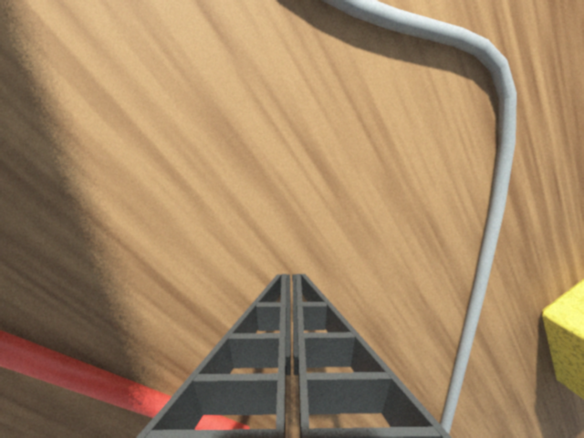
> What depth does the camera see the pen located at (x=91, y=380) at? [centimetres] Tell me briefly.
9.1 centimeters, roughly.
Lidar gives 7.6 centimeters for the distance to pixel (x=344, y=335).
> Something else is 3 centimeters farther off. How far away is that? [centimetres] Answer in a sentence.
Going by the figure you gave, it's 10.6 centimeters.
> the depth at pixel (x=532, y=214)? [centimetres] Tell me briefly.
Depth: 13.2 centimeters.
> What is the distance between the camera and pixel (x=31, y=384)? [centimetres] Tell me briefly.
9.2 centimeters from the camera.
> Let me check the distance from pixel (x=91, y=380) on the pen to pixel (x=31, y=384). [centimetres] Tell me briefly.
Straight line: 2 centimeters.
